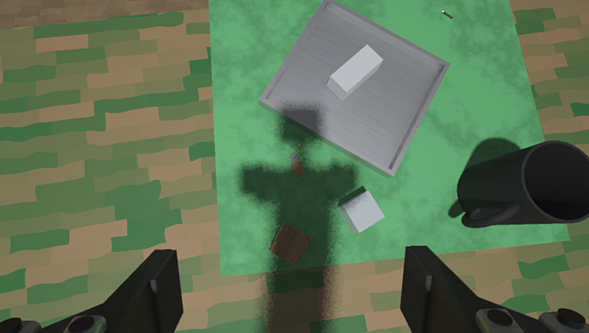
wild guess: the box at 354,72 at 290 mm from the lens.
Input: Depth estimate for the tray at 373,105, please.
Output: The tray at 373,105 sits about 428 mm away.
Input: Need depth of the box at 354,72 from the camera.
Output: Maybe 404 mm.
